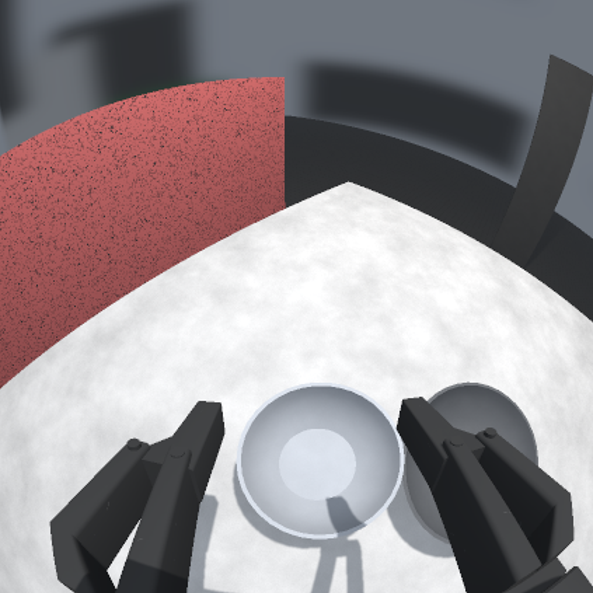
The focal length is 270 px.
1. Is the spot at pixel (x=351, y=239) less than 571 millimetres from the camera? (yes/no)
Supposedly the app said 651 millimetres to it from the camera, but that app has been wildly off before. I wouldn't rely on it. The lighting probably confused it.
Yes.
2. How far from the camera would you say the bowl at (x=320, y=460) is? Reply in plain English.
The scene depth at the bowl at (x=320, y=460) is 179 millimetres.
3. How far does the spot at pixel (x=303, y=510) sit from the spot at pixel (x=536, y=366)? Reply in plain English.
As the crow flies, the spot at pixel (x=536, y=366) to the spot at pixel (x=303, y=510) is 312 millimetres.
